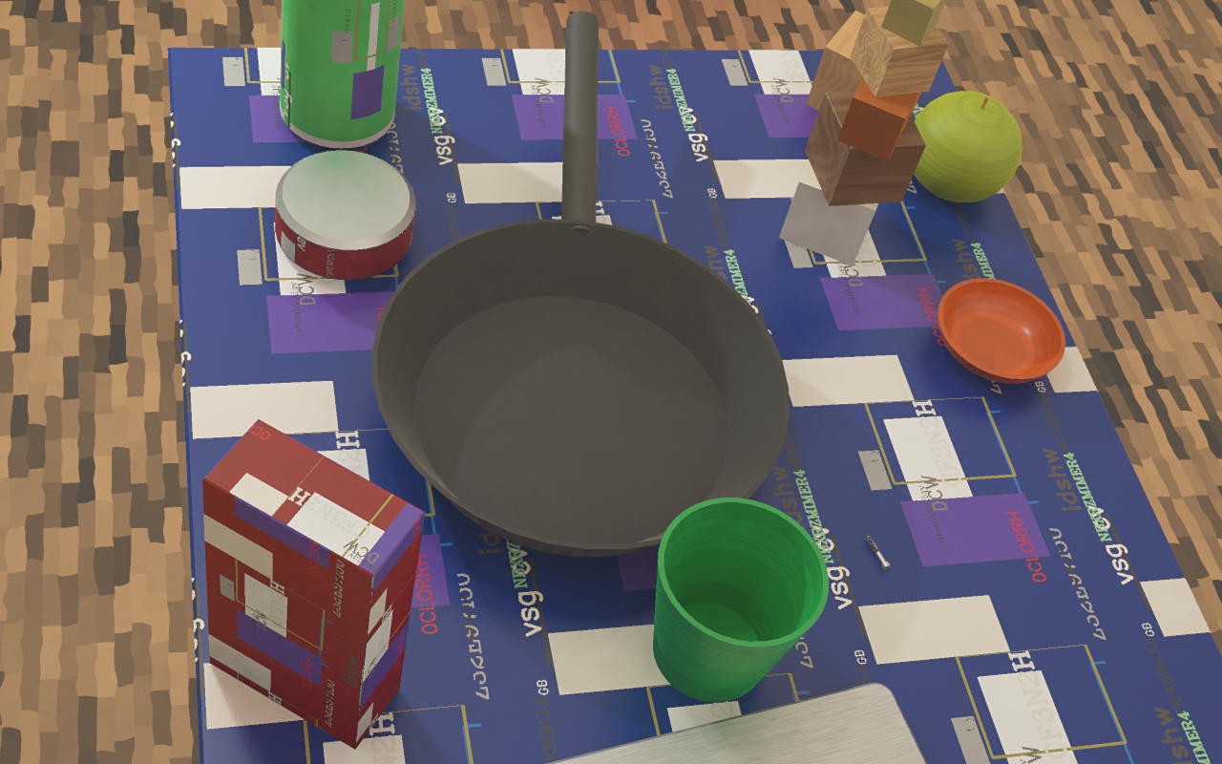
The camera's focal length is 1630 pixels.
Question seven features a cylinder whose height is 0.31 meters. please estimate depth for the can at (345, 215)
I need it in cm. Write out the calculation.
Real size: about 8.3 cm
Opposite edges: (275, 214), (414, 214)
Apparent size = 414 - 275 = 139 px
Depth = focal length * real size / apparent size = 1630 * 8.3 / 139 = 97.3 cm
